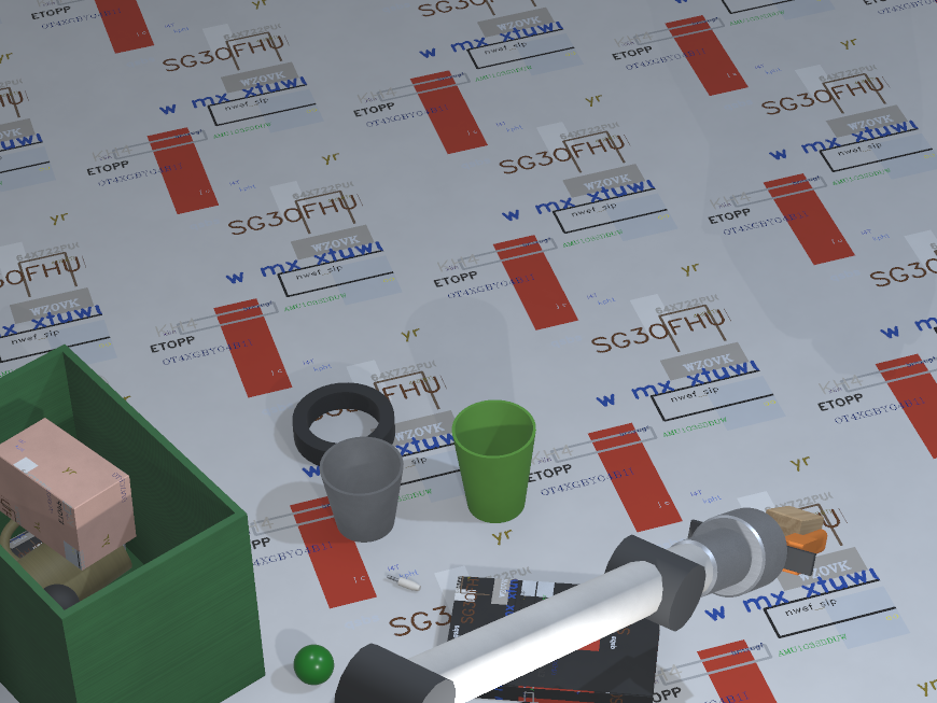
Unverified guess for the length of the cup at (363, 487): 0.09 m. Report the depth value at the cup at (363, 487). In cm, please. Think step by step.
True size ≈ 10.4 cm
Endpoints: (361, 437), (361, 542)
Size in the image = 542 - 437 = 105 px
Focal length ≈ 3010 px
Distance from the camera = focal length · true size / size in the image = 3010 · 10.4 / 105 = 298.1 cm
